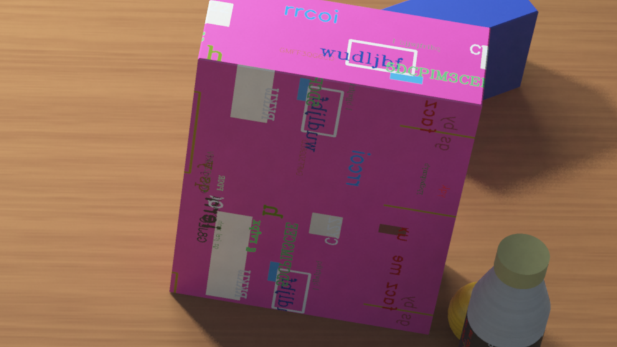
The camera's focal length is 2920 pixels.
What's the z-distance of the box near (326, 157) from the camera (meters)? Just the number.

1.67

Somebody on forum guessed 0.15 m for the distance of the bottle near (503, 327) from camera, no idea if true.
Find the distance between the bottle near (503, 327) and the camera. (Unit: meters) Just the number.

1.65

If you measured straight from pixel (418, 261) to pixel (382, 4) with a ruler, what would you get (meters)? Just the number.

0.29

